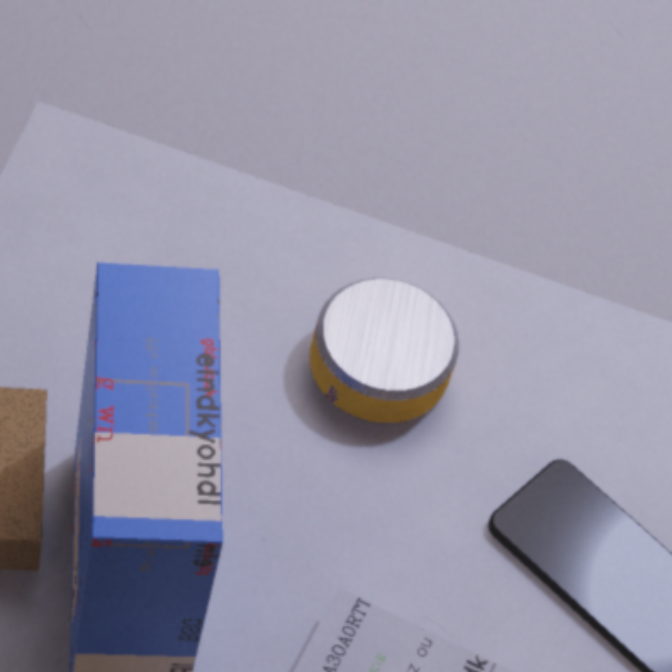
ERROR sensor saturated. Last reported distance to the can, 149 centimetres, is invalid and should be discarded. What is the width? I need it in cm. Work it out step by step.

Depth ≈ 138.3 cm
Edges: (316, 328), (451, 373)
Size in the image = √((451 − 316)² + (373 − 328)²) = 142 px
Focal length ≈ 2380 px
True size = depth × size in the image ÷ focal length = 138.3 × 142 ÷ 2380 = 8.3 cm
